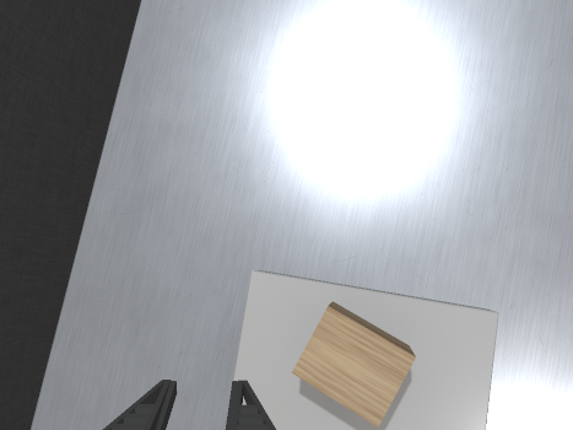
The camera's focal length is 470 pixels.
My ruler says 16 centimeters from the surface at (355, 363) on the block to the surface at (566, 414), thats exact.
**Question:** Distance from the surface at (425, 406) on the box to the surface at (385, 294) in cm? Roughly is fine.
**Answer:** approximately 7 centimeters

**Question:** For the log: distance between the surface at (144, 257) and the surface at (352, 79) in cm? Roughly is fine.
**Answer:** approximately 22 centimeters

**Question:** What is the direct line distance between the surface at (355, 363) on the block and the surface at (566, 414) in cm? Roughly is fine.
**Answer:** 16 centimeters

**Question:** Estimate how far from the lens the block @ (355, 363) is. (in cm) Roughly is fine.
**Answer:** approximately 28 centimeters

